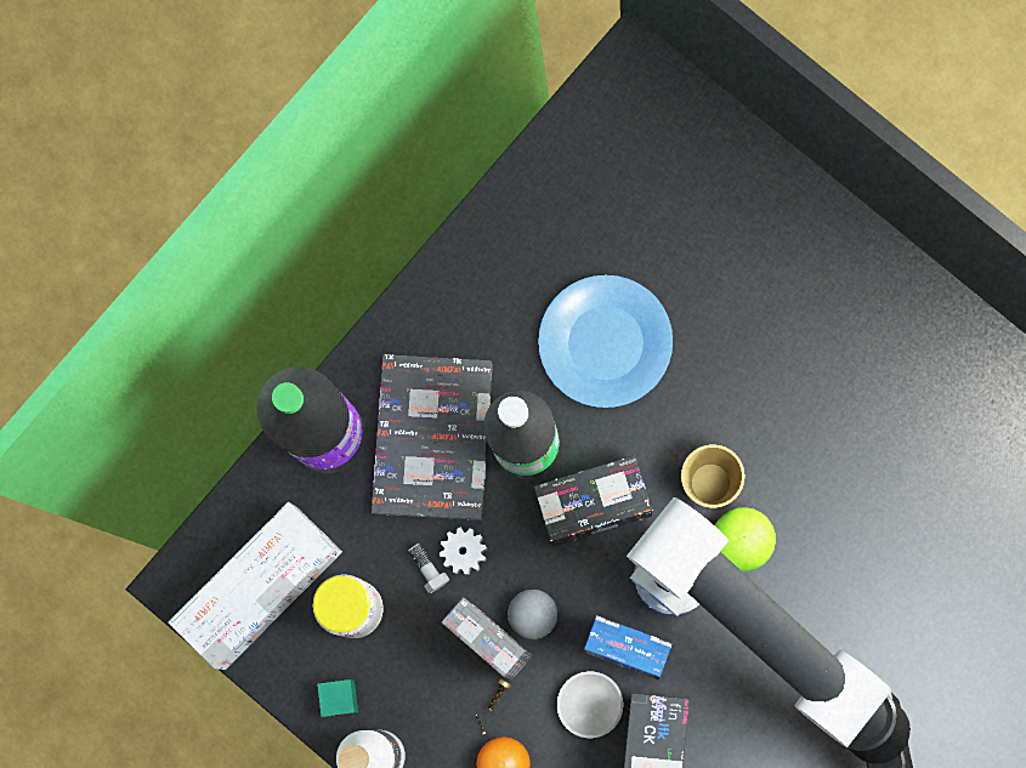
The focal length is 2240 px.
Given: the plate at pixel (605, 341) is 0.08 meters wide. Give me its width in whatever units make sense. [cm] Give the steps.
True size = 8.0 cm, as given
No estimate is needed, so the answer is 8.0 cm.
